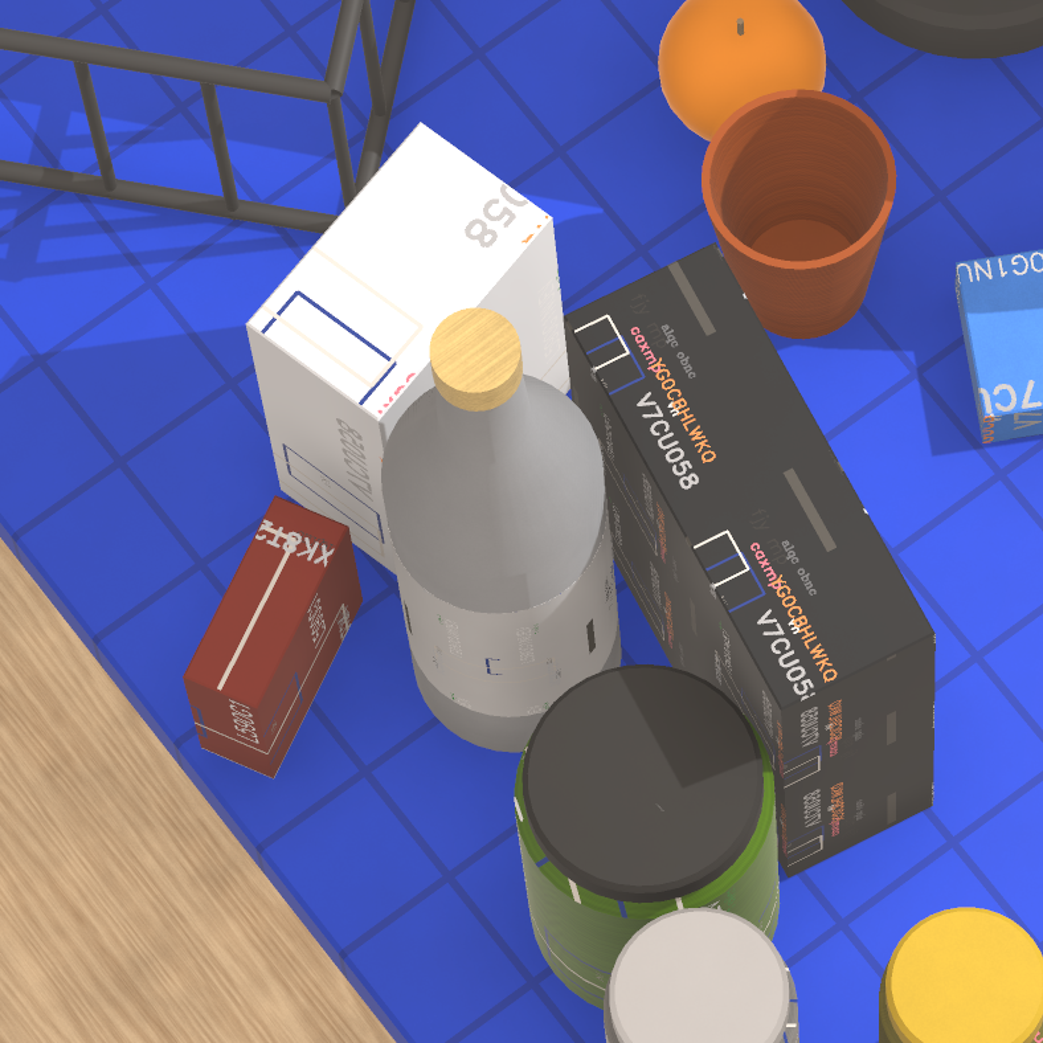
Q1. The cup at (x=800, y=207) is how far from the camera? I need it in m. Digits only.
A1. 2.88

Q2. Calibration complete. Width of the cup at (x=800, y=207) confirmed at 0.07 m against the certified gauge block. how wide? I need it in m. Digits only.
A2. 0.07

